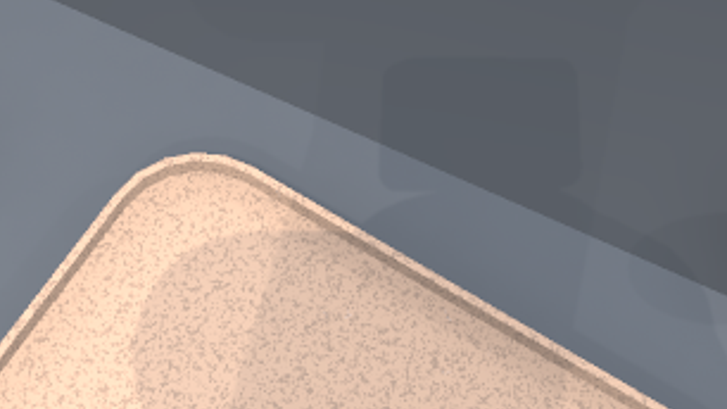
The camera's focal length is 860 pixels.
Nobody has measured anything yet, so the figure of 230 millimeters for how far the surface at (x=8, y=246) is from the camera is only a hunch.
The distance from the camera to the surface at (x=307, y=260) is 292 millimeters.
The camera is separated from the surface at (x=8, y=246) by 283 millimeters.
